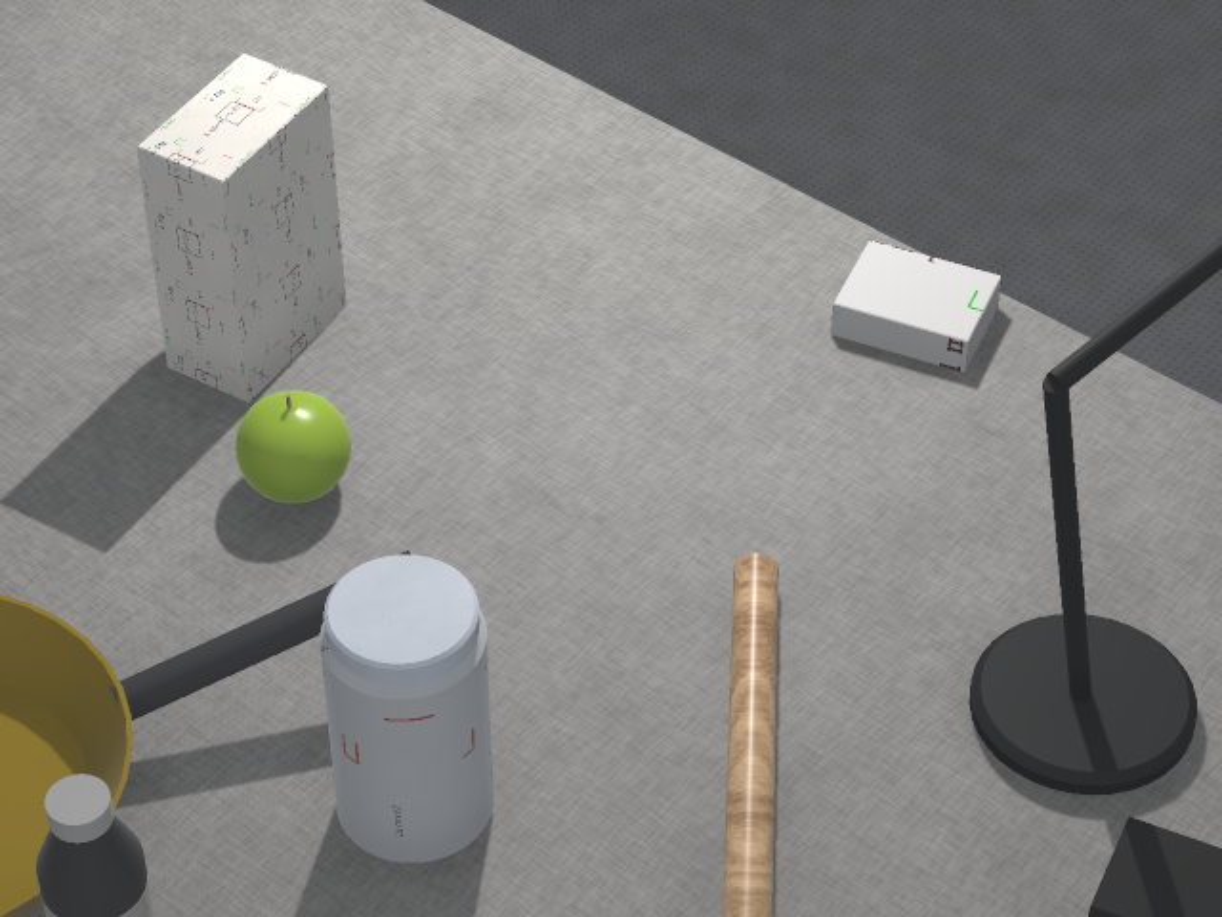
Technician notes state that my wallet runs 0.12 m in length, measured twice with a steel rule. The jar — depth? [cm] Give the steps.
True span ≈ 8.1 cm
Edges: (327, 717), (490, 700)
Span in pixels = √((490 − 327)² + (717 − 700)²) = 164 px
Focal length ≈ 2980 px
Distance from the camera = focal length × true span ÷ span in pixels = 2980 × 8.1 ÷ 164 = 147.2 cm
